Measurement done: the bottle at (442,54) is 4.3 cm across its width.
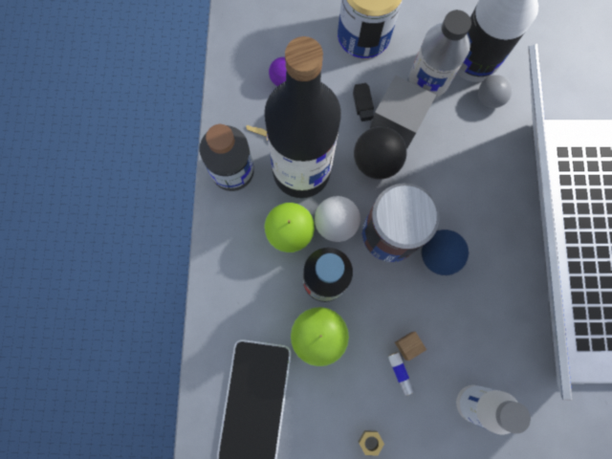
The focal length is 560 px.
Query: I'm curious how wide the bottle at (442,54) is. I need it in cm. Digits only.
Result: 4.3
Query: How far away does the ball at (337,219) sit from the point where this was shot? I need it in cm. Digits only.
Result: 55.2
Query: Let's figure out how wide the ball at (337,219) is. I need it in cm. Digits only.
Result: 4.5
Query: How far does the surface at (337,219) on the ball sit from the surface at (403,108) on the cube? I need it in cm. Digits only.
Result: 13.7
